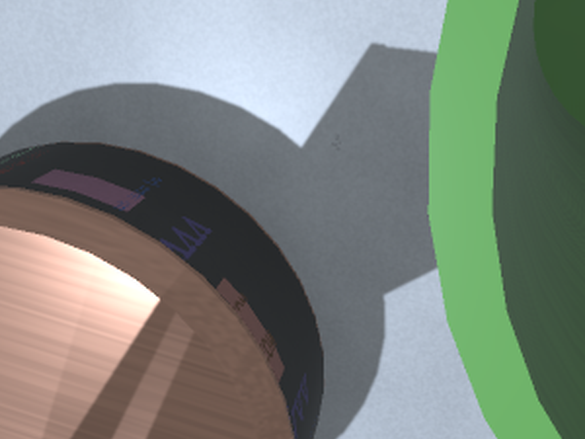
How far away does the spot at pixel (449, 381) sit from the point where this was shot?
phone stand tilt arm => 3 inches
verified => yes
5.2 inches

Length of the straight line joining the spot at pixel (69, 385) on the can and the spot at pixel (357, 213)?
2.1 inches

